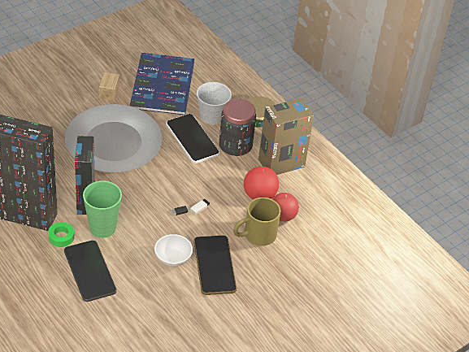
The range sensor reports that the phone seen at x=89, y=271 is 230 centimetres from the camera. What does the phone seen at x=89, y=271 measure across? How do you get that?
Distance from the camera ≈ 230.0 cm (your figure)
Edges: (74, 276), (106, 264)
Apparent span = √((106 − 74)² + (276 − 264)²) = 34 px
Focal length ≈ 1140 px
Actual span = distance from the camera × apparent span / focal length = 230.0 × 34 / 1140 = 6.9 cm
